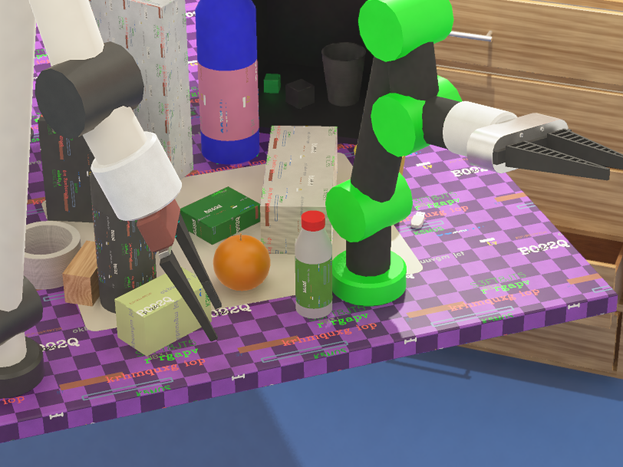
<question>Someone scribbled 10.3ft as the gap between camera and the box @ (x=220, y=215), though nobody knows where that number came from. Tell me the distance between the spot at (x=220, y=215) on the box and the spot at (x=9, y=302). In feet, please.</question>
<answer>1.4</answer>
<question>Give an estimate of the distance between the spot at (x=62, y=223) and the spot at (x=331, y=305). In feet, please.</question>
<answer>1.3</answer>
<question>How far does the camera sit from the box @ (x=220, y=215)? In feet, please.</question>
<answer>7.9</answer>
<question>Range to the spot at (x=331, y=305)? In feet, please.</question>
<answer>7.3</answer>
